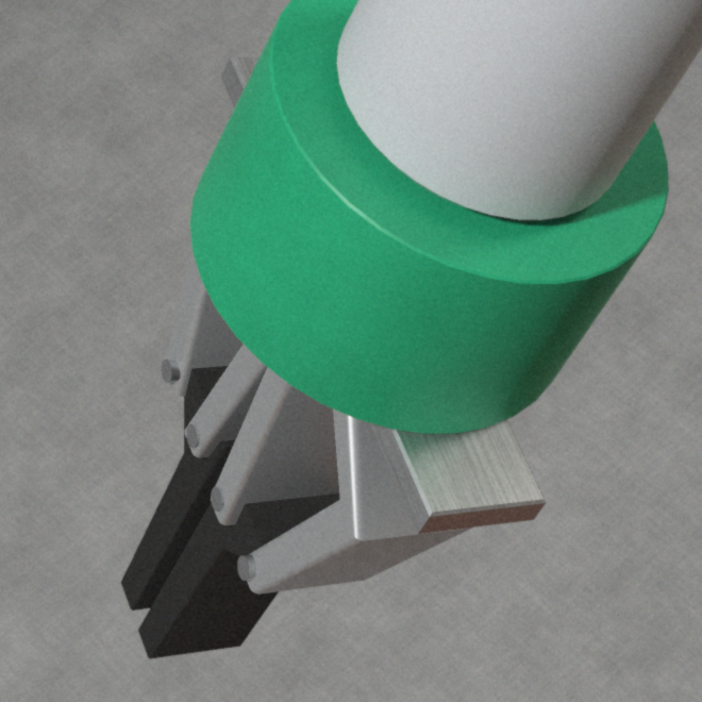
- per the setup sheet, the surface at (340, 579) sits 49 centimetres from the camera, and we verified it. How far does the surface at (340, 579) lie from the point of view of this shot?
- 49 centimetres
